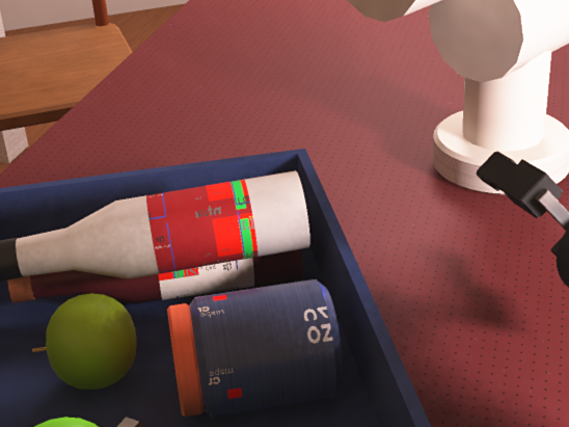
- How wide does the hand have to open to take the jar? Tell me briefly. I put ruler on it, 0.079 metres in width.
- 0.079 metres wide.
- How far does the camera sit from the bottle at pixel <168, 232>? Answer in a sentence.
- The depth is 0.508 metres.
